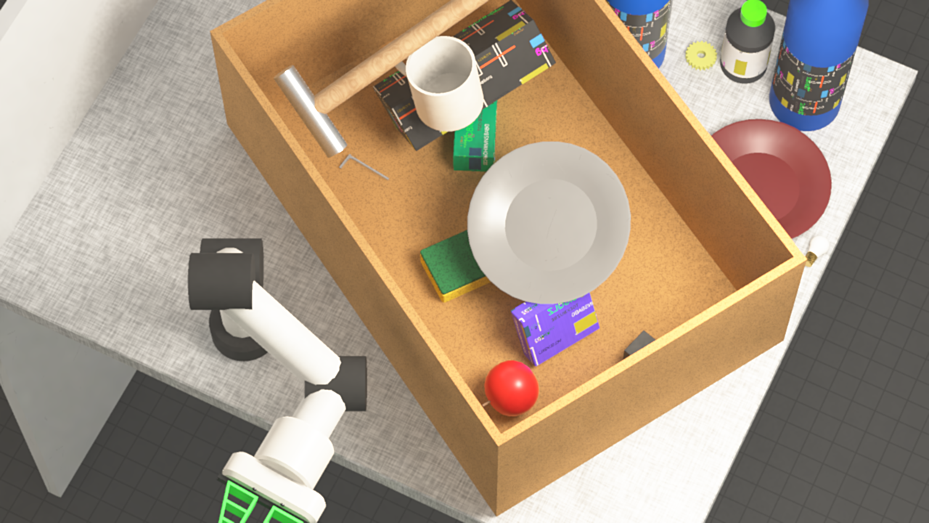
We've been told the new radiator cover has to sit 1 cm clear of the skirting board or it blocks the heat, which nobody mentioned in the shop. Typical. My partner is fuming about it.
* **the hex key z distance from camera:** 298 cm
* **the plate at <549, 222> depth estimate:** 285 cm
